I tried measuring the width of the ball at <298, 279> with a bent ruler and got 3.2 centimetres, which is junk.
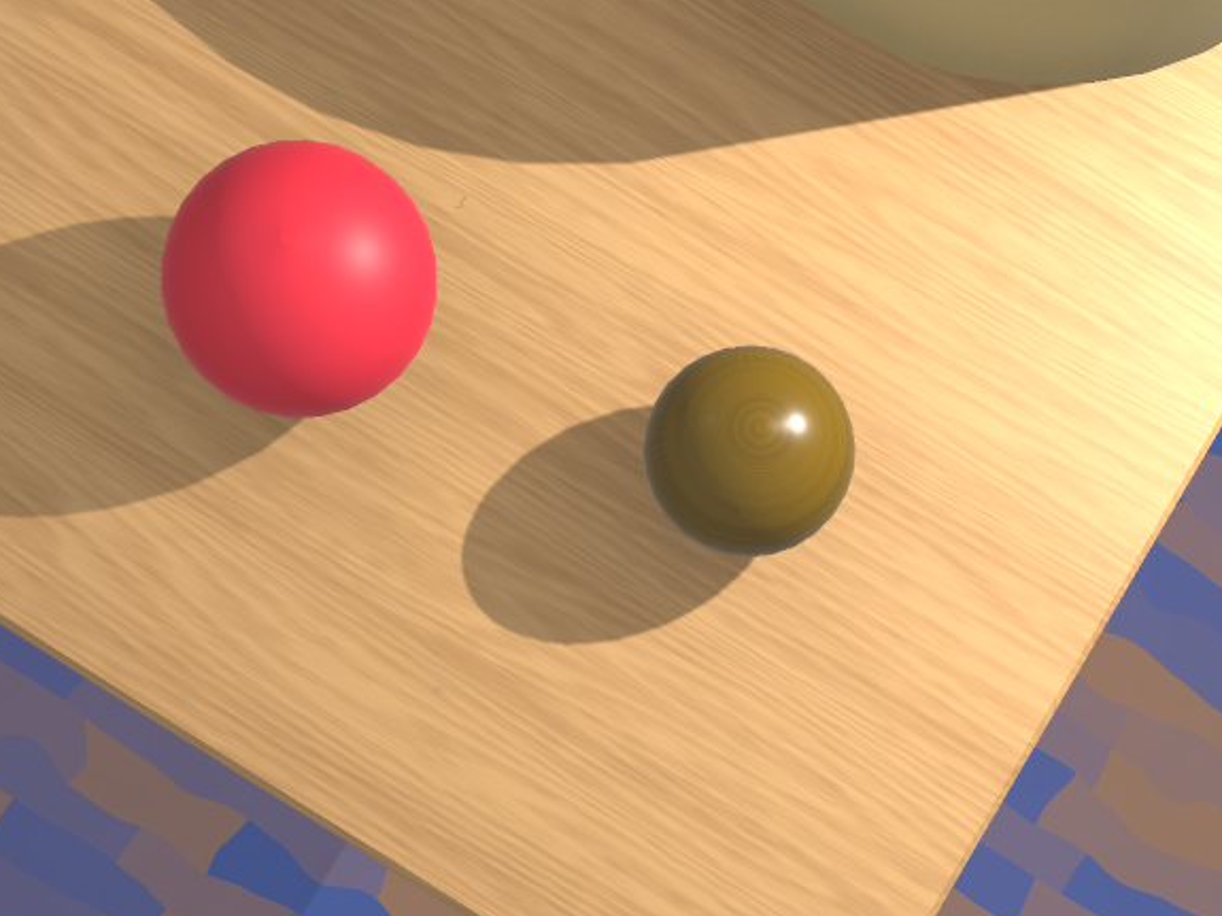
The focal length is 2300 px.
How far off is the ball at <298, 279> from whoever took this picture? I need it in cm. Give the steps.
True size ≈ 6.5 cm
Edge pixels: (176, 339), (421, 216)
Size in pixels = √((421 − 176)² + (339 − 216)²) = 274 px
Distance from the camera = focal length × true size / size in pixels = 2300 × 6.5 / 274 = 54.6 cm
